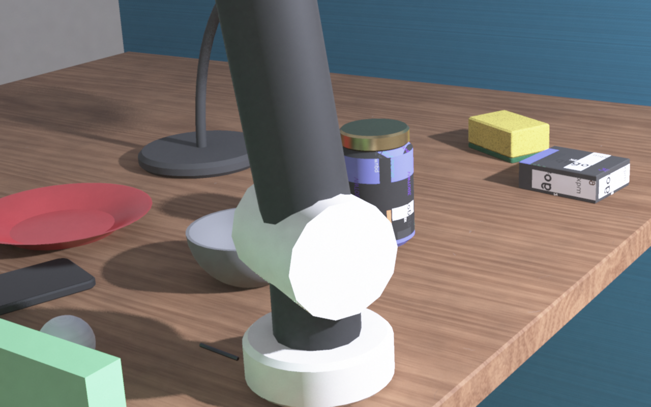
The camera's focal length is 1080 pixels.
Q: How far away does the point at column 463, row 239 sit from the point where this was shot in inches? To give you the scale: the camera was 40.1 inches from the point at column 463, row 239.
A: 40.1 inches
